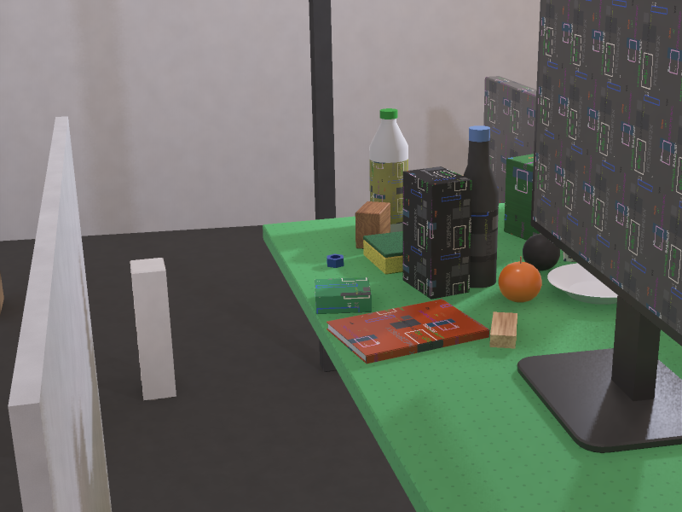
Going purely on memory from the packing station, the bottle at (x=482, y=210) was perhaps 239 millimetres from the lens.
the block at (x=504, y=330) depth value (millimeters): 1250
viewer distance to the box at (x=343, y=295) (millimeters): 1353
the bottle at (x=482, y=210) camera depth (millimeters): 1404
